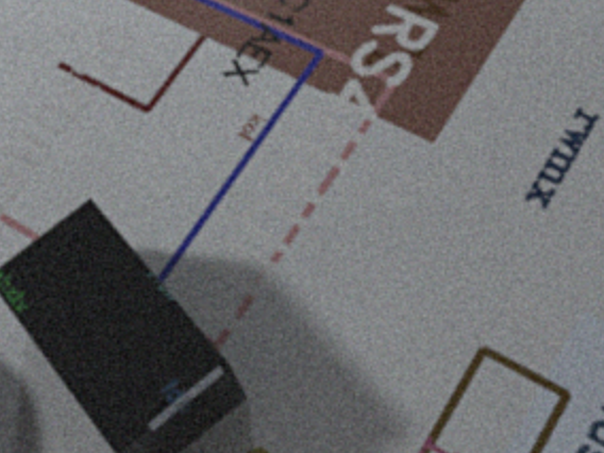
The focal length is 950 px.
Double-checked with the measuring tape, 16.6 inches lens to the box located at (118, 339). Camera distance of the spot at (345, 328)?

The distance between the lens and the spot at (345, 328) is 18.8 inches.

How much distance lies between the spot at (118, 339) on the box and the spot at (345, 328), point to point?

A string stretched from the spot at (118, 339) on the box to the spot at (345, 328) would measure 4.7 inches.

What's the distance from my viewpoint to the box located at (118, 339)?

The camera sees the box located at (118, 339) at a depth of 16.6 inches.

